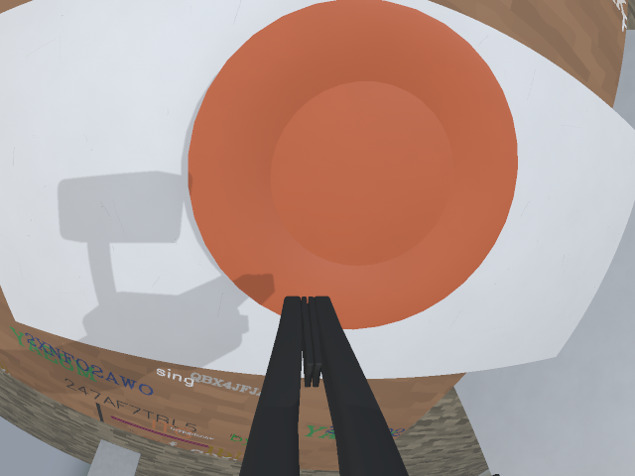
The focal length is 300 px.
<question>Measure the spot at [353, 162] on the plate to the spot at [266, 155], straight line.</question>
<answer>4.4 cm</answer>
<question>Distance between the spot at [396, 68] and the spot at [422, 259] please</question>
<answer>10.8 cm</answer>
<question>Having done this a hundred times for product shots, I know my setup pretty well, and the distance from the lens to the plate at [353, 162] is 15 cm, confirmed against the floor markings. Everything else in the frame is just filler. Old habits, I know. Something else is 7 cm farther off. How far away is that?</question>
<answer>22 cm</answer>
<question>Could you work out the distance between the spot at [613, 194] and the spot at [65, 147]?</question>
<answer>43 cm</answer>
